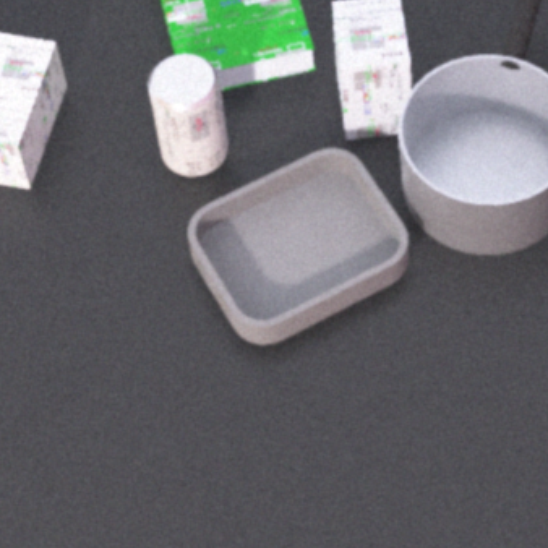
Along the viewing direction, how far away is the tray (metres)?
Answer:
Relative to the camera, the tray sits at a depth of 2.03 m.
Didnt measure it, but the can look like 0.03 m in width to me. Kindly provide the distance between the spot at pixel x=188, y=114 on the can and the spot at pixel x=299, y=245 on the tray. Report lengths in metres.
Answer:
The 3D distance between the spot at pixel x=188, y=114 on the can and the spot at pixel x=299, y=245 on the tray comes to 0.17 m.
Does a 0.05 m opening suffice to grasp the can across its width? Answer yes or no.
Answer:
No
